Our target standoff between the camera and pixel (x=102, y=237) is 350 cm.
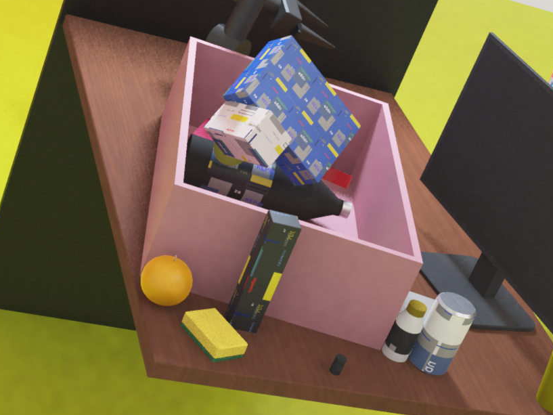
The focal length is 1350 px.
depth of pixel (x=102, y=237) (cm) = 318
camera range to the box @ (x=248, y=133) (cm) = 215
